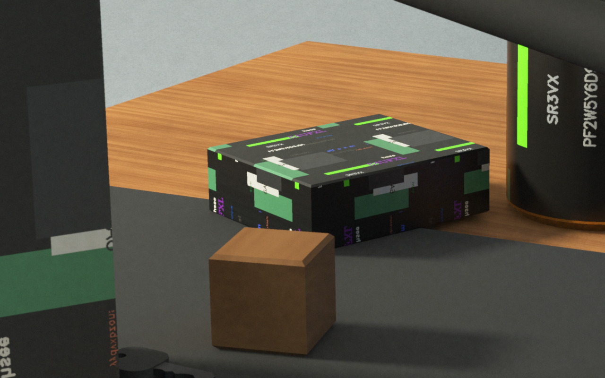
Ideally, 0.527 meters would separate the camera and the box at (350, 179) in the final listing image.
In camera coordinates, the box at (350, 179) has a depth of 0.731 meters.
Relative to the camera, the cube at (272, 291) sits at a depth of 0.623 meters.
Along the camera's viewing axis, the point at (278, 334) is 0.627 meters out.
